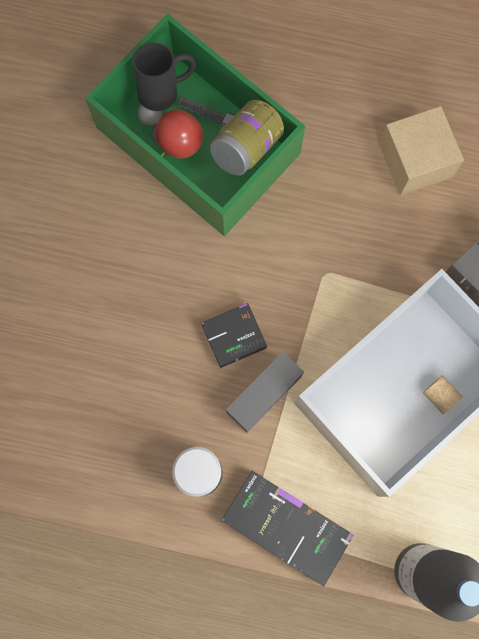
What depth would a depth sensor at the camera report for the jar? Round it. 1.4 meters
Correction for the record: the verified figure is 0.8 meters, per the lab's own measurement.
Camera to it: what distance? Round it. 0.8 meters
